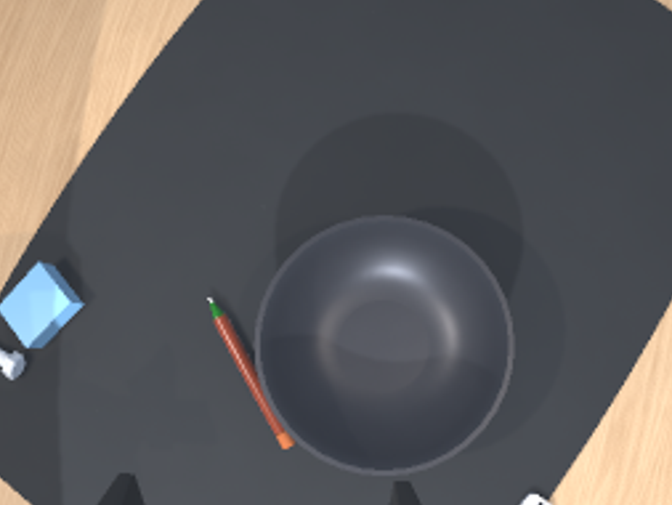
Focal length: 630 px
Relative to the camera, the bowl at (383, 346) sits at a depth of 36 cm.
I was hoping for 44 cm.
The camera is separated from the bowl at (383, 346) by 36 cm.
